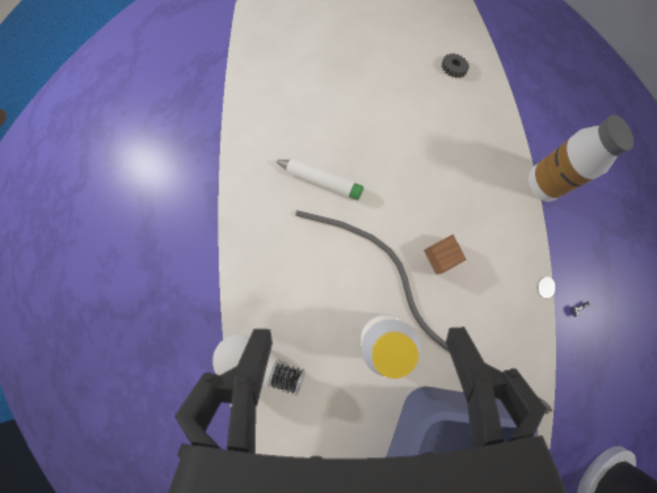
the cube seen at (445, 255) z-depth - 10.5 inches
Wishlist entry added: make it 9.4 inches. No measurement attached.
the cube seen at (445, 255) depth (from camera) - 10.5 inches
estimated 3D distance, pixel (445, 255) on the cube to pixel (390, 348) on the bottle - 4.3 inches
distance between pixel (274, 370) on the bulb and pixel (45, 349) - 14.2 inches
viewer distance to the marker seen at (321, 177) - 11.7 inches
